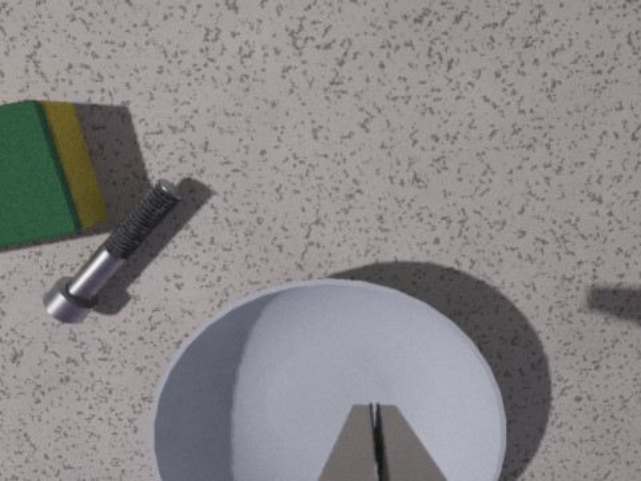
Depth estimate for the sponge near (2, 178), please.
roughly 0.239 metres
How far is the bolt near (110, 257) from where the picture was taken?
roughly 0.264 metres
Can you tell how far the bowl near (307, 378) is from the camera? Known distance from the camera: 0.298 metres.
0.298 metres
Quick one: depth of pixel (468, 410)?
roughly 0.277 metres
